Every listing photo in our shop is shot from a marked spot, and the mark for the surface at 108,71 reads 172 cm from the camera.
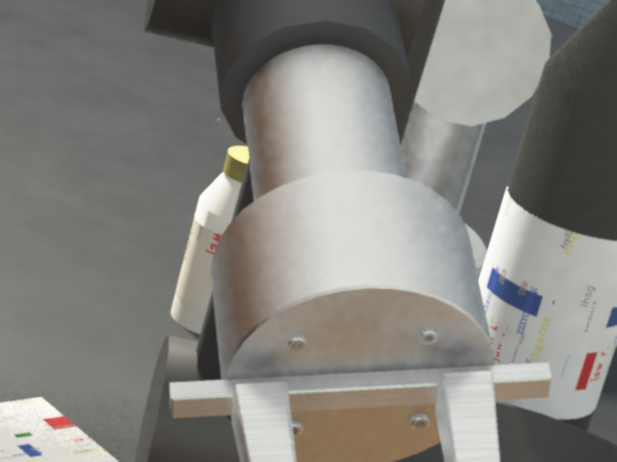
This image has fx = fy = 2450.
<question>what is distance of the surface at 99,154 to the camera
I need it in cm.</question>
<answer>about 156 cm</answer>
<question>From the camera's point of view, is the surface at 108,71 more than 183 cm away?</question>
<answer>no</answer>
